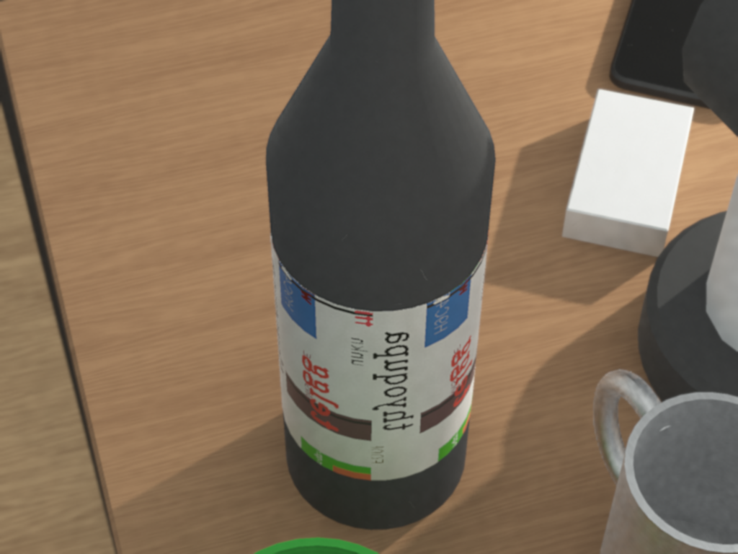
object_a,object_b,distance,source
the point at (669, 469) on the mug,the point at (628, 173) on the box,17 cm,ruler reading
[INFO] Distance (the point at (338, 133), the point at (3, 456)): 131 cm
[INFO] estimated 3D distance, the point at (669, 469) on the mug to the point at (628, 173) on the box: 17 cm
